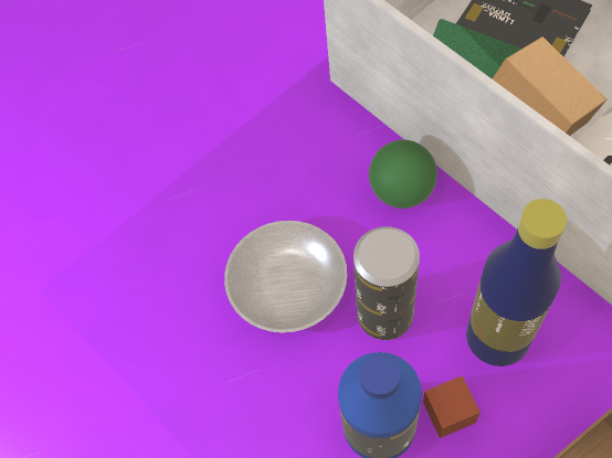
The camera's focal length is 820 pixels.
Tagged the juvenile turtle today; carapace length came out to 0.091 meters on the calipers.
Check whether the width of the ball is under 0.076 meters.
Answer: Yes.
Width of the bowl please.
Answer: Around 0.114 meters across.
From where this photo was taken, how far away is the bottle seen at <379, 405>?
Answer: I'd say 0.602 meters.
